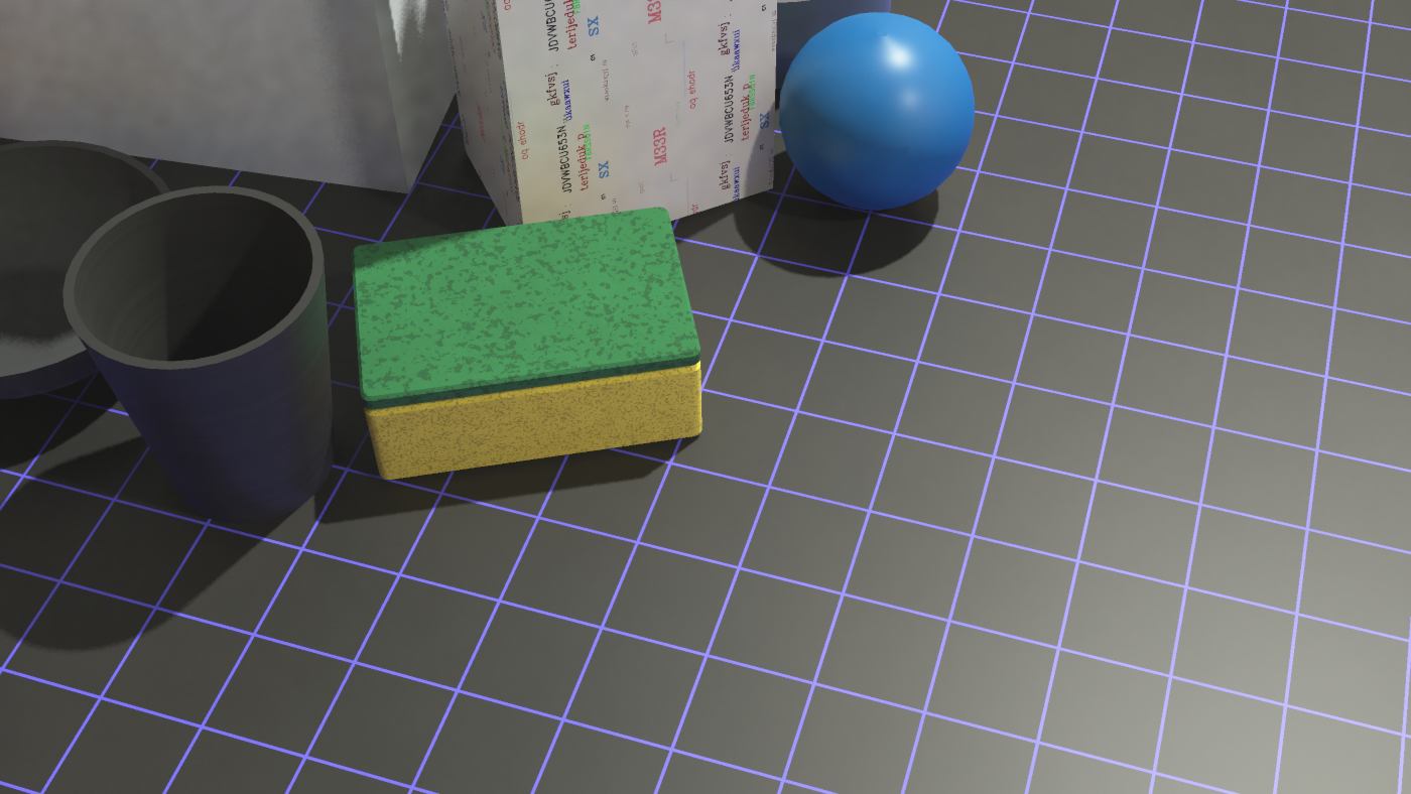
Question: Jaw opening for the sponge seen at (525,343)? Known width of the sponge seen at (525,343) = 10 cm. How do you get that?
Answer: Real span: about 10.0 cm (your figure)
There's nothing to calculate: the width is 10.0 cm.
